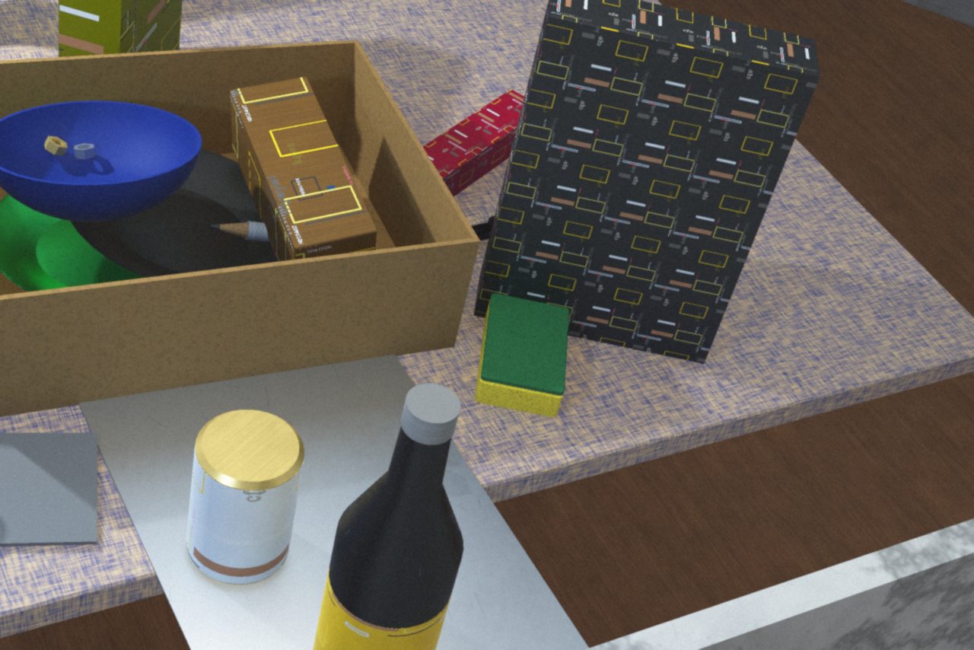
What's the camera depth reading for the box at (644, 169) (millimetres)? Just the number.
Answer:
1199
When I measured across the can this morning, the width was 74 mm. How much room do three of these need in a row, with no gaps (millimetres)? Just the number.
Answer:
222
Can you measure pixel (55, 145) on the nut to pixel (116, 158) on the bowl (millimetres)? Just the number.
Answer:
55
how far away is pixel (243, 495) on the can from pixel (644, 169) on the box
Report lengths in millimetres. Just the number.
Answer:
448
